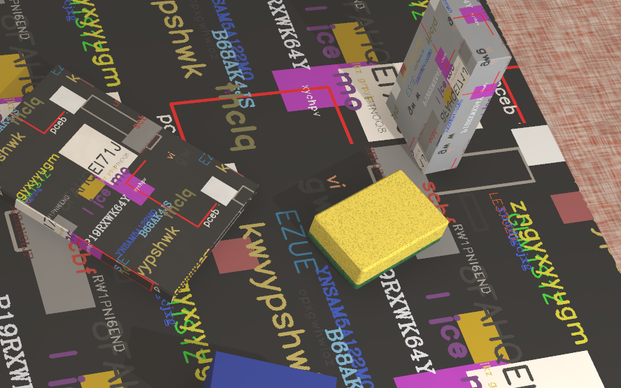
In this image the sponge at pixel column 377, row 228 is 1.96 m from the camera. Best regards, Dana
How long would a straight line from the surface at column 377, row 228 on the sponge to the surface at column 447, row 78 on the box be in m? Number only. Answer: 0.19
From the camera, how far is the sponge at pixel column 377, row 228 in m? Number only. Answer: 1.96
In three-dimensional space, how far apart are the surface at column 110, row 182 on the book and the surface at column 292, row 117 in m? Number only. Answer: 0.25
